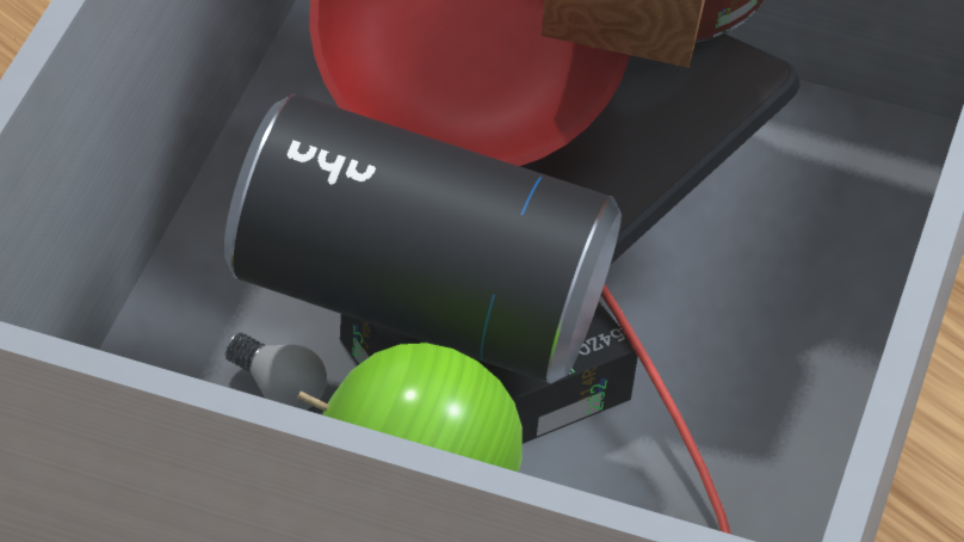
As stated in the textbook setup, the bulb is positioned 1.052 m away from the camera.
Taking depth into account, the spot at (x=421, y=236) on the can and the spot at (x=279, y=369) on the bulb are 0.109 m apart.
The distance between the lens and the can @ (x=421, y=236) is 0.964 m.
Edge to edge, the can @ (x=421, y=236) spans 0.064 m.
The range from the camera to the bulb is 1.052 m.
